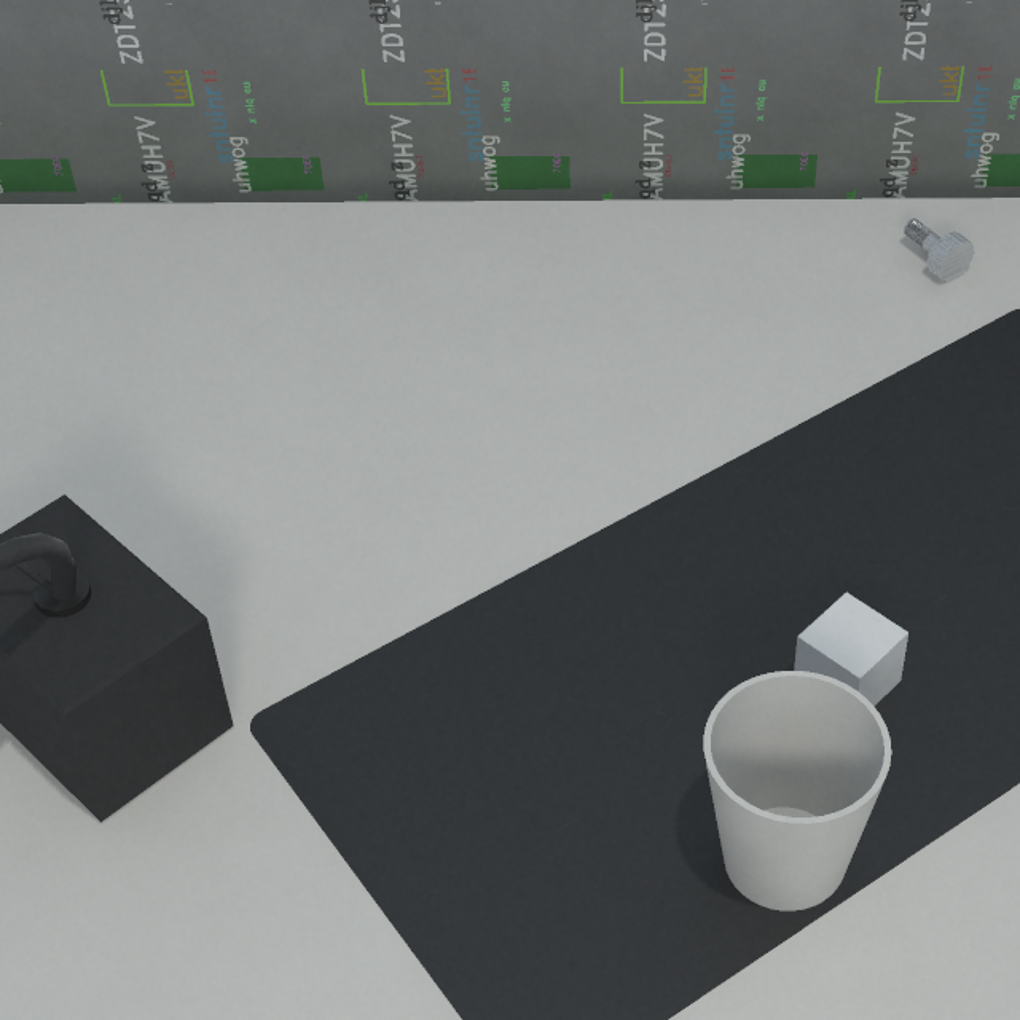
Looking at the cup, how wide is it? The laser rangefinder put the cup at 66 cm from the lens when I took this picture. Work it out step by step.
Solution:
Depth = 66.0 cm (as stated)
Edge pixels: (715, 804), (886, 772)
Size in the image = √((886 - 715)² + (804 - 772)²) = 174 px
Focal length ≈ 1940 px
Actual size = depth · size in the image / focal length = 66.0 · 174 / 1940 = 5.9 cm
